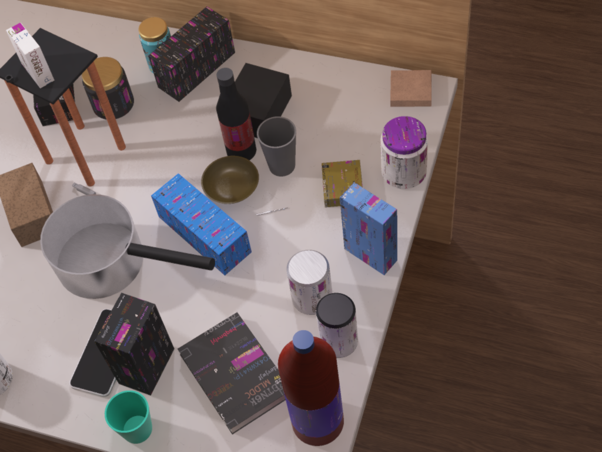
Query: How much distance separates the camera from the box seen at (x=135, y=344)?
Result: It's roughly 1.63 meters from the lens.
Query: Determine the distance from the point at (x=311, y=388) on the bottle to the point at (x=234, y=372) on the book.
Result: approx 0.28 meters
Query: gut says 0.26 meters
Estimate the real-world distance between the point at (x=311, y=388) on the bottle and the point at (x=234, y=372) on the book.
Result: That's roughly 0.28 meters.
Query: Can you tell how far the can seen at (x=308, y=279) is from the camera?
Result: Somewhere near 1.73 meters.
